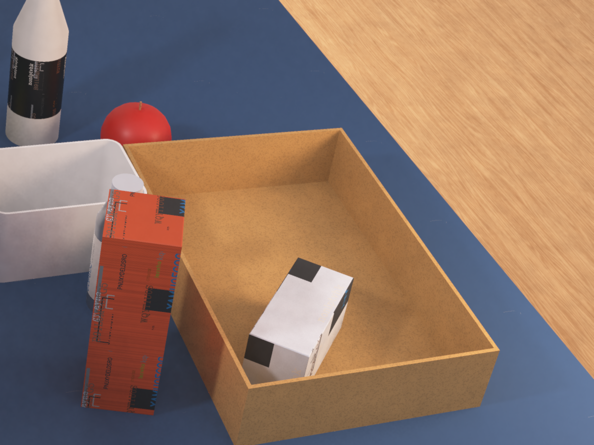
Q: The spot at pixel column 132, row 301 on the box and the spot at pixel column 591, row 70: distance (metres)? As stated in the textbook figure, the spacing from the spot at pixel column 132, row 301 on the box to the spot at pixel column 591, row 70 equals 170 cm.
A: 1.7 metres.
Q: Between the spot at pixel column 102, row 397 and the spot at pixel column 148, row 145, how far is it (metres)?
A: 0.25 metres.
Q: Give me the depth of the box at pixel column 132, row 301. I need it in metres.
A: 0.92 metres.
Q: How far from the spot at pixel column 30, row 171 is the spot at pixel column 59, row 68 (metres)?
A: 0.1 metres.
